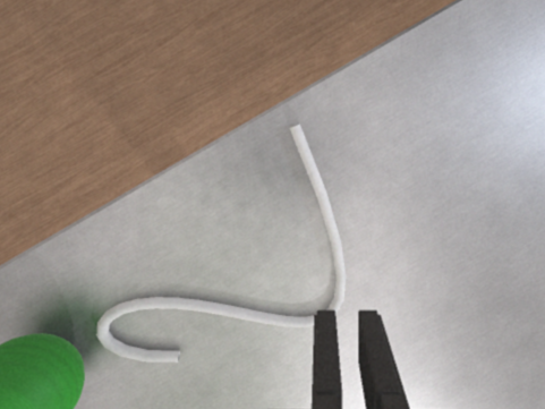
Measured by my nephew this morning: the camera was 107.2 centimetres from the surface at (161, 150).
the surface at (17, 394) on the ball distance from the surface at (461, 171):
27.7 centimetres.
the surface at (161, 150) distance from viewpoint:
107.2 centimetres.
